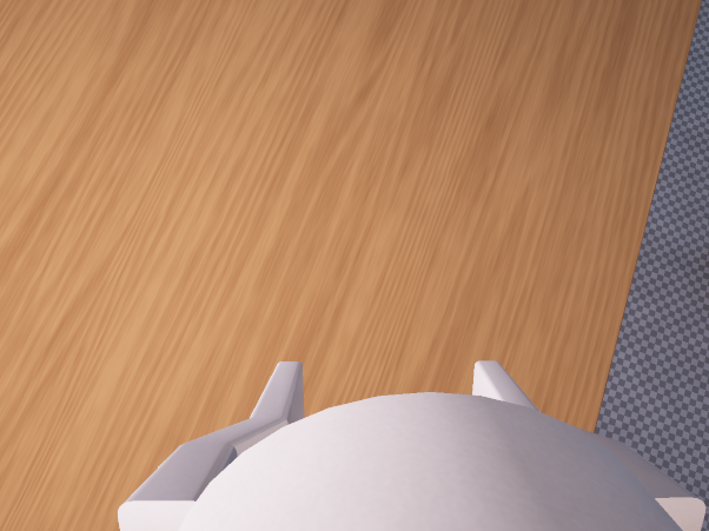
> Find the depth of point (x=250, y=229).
Approximately 14.6 inches.
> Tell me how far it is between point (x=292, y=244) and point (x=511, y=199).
The distance is about 8.1 inches.
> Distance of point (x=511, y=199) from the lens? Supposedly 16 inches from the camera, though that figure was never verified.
That's 15 inches.
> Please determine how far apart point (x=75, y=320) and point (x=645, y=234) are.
roughly 51.9 inches
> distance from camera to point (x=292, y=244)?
Around 14.5 inches.
